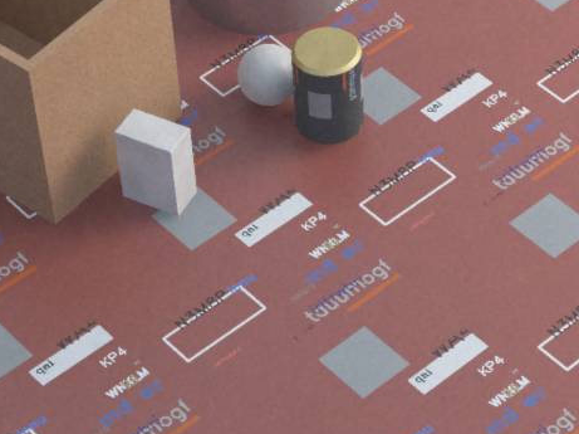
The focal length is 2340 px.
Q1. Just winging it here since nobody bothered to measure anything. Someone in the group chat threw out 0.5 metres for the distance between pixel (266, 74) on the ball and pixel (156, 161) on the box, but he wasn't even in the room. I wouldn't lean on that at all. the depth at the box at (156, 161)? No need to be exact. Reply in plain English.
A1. The distance between the lens and the box at (156, 161) is 2.4 metres.

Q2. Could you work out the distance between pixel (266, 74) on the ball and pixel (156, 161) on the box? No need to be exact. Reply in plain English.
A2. Straight-line distance, pixel (266, 74) on the ball to pixel (156, 161) on the box: 0.2 metres.

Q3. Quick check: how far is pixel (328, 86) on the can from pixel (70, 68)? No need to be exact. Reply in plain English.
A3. Between pixel (328, 86) on the can and pixel (70, 68), the distance is 0.3 metres.

